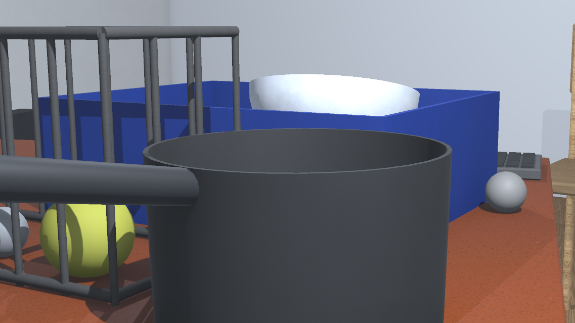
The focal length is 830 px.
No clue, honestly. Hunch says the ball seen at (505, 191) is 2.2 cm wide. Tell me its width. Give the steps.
Depth ≈ 85.6 cm
Opposite edges: (485, 191), (526, 191)
Apparent size = 526 - 485 = 41 px
Real size = depth × apparent size / focal length = 85.6 × 41 / 830 = 4.2 cm
